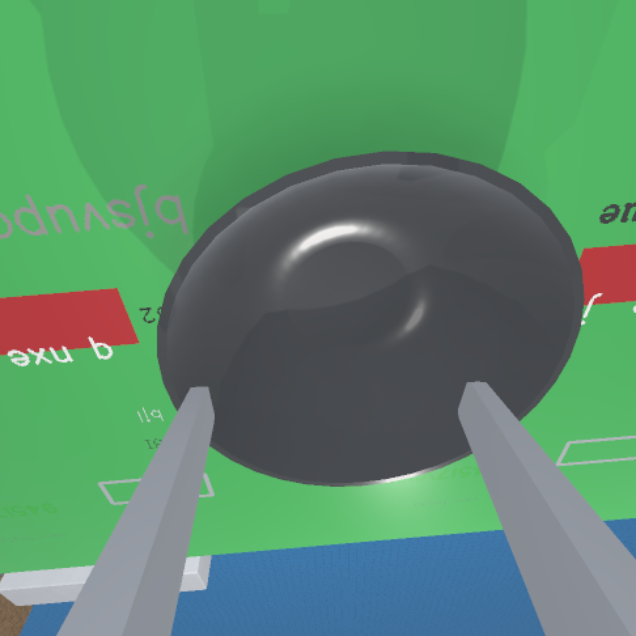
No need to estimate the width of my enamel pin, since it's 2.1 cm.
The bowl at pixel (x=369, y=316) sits 17.2 cm from the camera.
